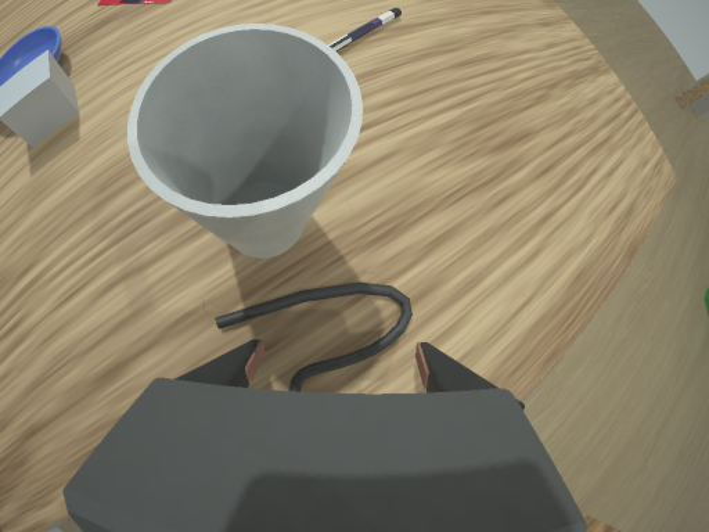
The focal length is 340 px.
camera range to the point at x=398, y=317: 18.9 cm
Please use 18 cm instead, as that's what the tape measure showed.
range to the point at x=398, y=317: 18 cm
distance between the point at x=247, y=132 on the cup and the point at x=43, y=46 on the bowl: 24.1 cm
